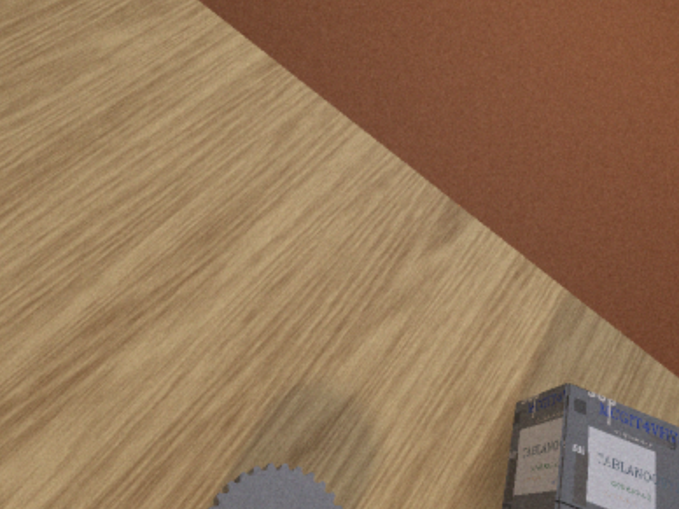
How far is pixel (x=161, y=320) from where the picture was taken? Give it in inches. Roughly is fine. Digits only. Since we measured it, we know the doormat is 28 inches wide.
8
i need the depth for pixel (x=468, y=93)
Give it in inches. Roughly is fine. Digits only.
52
